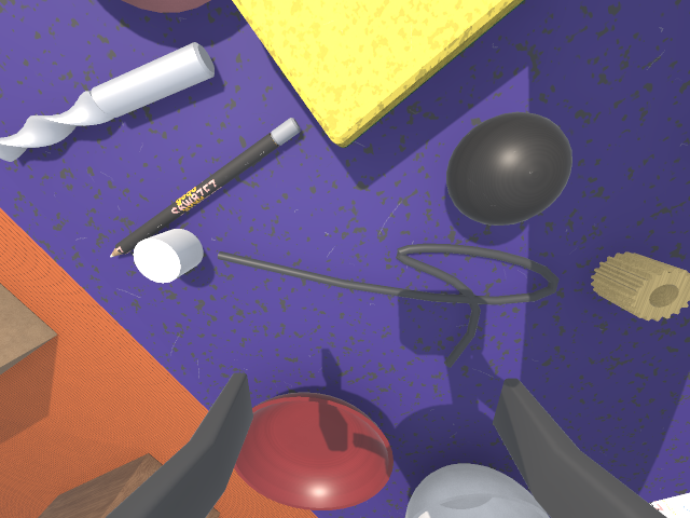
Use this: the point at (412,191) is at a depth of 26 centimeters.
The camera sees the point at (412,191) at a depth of 26 centimeters.
